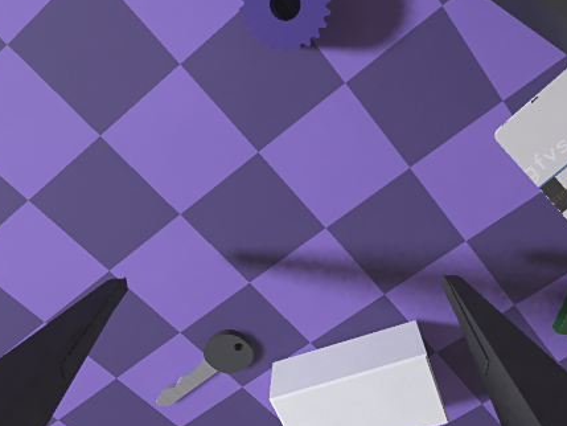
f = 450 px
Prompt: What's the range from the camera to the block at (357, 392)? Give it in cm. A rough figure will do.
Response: 18 centimeters

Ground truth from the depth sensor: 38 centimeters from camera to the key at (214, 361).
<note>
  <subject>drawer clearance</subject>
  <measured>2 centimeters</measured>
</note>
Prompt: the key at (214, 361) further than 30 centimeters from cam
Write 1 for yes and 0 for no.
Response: 1

